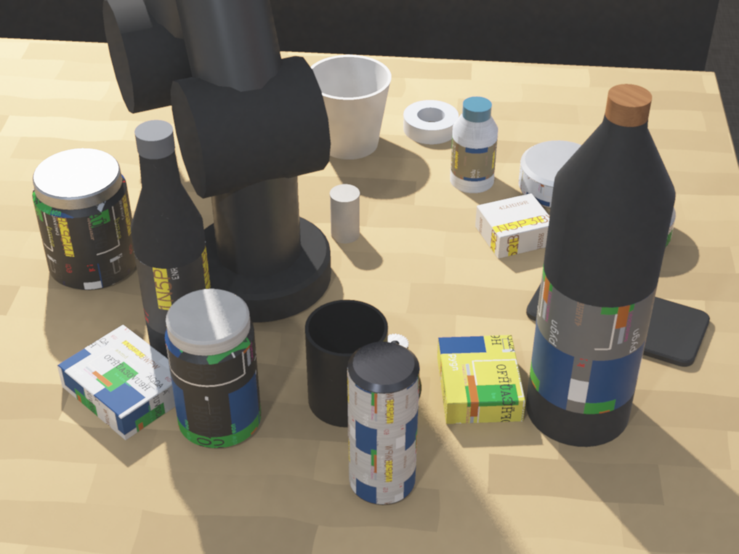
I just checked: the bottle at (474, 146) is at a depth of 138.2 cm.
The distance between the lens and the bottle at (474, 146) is 138.2 cm.
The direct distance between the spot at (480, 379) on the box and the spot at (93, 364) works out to 37.9 cm.
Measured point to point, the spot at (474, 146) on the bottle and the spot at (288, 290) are 30.7 cm apart.
